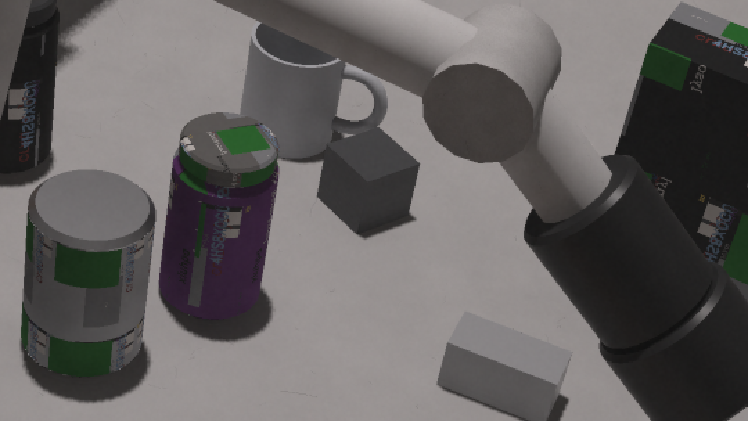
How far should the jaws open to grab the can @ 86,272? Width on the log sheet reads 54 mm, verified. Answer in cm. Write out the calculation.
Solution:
Physical span ≈ 5.4 cm (from the question)
No estimate is needed, so the answer is 5.4 cm.
